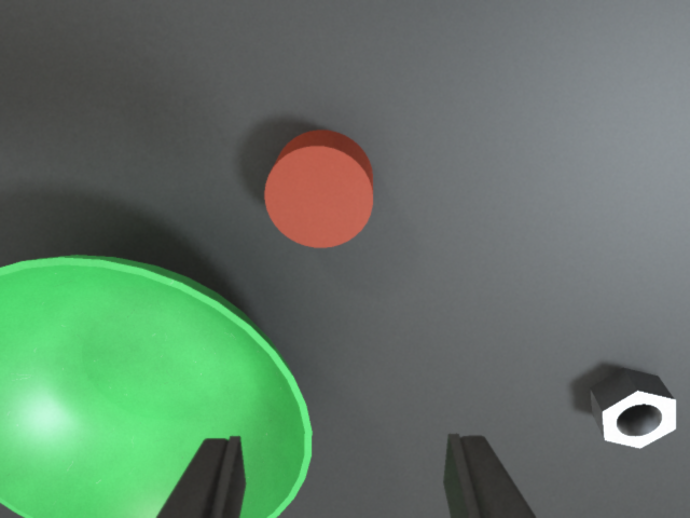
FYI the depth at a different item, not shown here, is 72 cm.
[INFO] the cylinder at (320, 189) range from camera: 20 cm
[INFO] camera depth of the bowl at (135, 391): 28 cm
